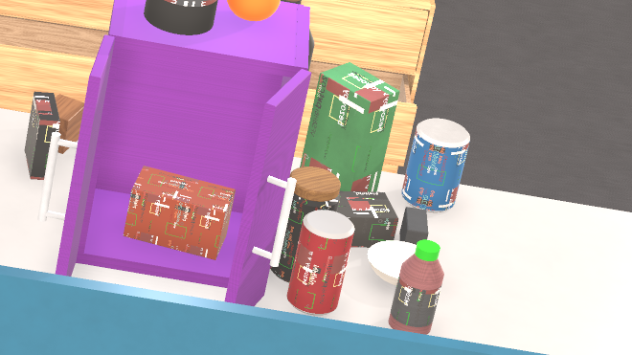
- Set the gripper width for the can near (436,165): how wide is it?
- 0.07 meters
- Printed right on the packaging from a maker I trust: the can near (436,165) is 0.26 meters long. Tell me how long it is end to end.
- 0.26 meters
